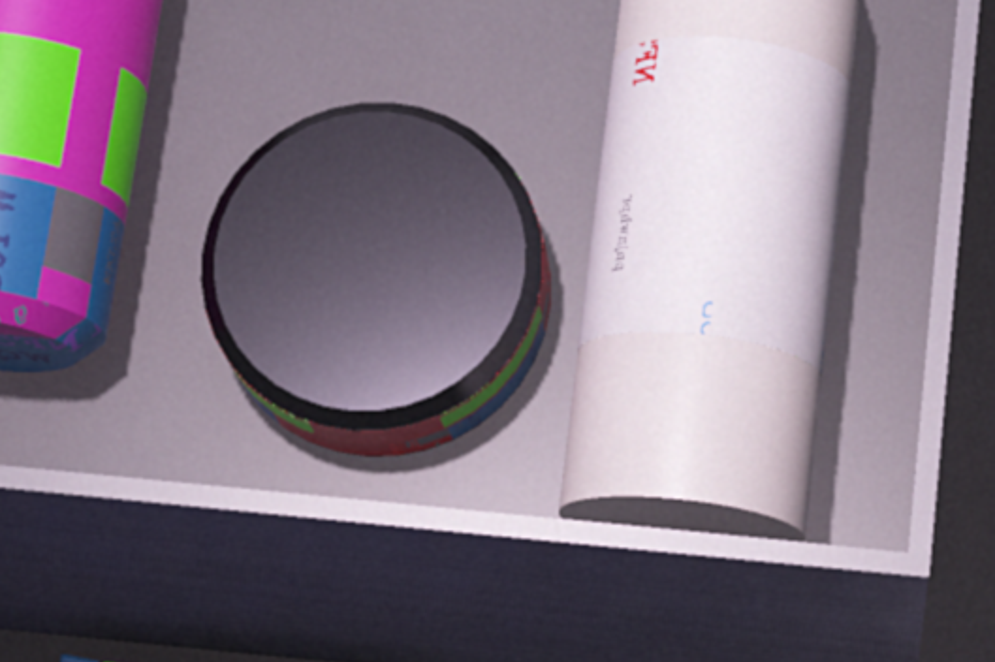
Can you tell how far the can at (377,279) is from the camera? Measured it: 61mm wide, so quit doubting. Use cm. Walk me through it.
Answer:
Real size ≈ 6.1 cm (your figure)
Edge pixels: (228, 362), (527, 196)
Size in the image = sqrt((527 - 228)^2 + (362 - 196)^2) = 342 px
Focal length ≈ 3500 px
Depth = focal length * real size / size in the image = 3500 * 6.1 / 342 = 62.4 cm
